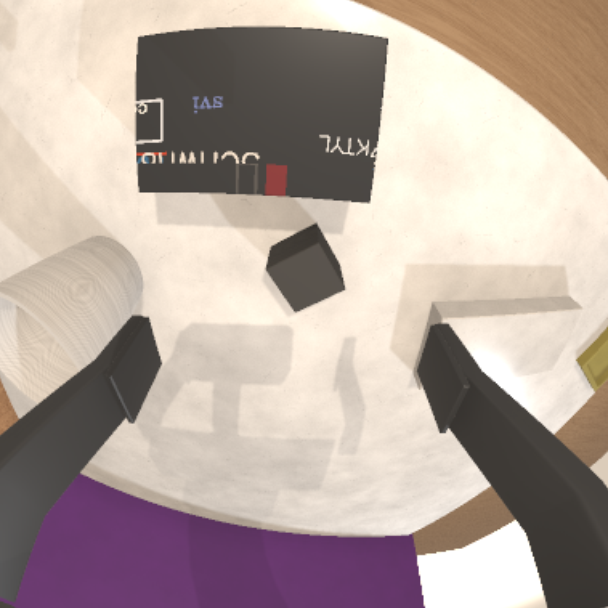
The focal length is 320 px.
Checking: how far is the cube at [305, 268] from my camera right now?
16.9 cm
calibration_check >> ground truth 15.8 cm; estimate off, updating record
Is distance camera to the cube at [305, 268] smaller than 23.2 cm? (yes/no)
yes
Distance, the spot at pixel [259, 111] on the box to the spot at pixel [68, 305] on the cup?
11.9 cm
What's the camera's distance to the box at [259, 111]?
10.4 cm
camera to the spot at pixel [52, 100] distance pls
12.5 cm
